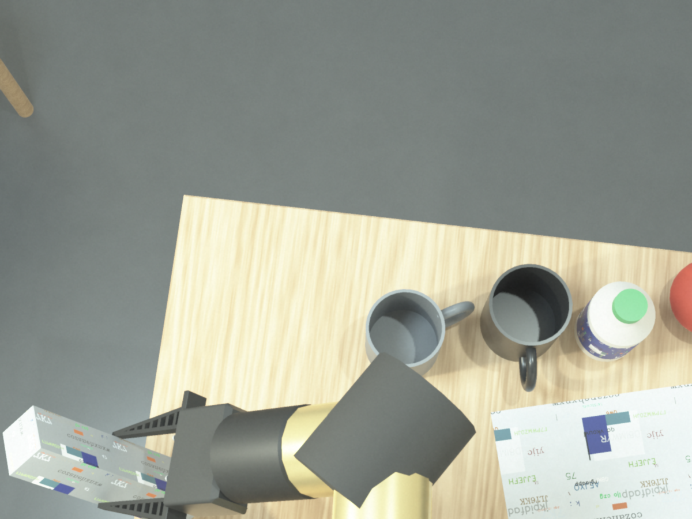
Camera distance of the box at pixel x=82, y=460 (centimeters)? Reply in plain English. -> Close to 112cm.
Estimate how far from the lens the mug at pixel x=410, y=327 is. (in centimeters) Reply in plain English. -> Approximately 133.9cm.
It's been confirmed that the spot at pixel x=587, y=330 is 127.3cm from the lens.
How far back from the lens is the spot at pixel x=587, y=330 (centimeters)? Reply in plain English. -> The stated value is 127.3cm.
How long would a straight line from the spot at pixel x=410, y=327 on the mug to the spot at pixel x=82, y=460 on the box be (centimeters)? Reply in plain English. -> I get 37cm.
